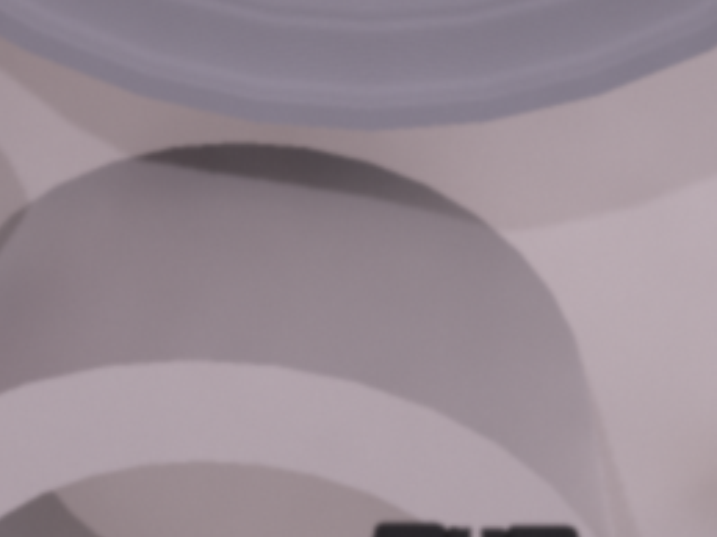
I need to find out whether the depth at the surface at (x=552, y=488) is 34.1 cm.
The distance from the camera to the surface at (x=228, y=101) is 15.2 cm.
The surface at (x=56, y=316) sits 15.5 cm from the camera.
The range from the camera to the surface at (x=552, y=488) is 15.3 cm.
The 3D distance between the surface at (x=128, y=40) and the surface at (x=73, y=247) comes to 3.2 cm.
